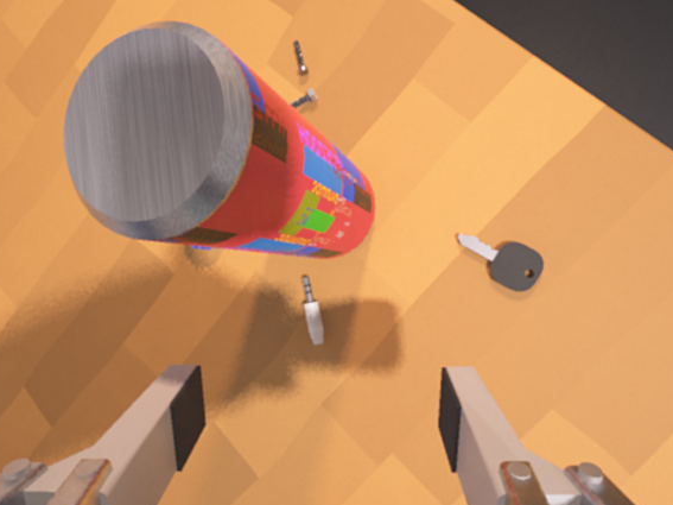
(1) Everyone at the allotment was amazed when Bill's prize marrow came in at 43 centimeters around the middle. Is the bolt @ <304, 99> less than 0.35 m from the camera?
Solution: Yes
